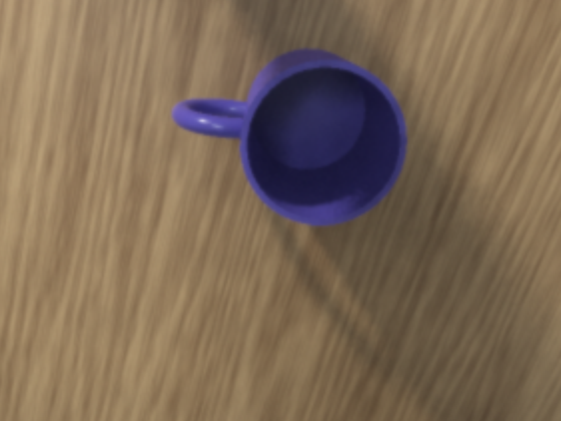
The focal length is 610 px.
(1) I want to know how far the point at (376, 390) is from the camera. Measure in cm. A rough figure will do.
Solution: That's 43 cm.
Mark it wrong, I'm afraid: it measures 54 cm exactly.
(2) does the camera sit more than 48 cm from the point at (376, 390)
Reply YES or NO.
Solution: YES
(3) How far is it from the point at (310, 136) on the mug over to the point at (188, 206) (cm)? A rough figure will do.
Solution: I get 11 cm.
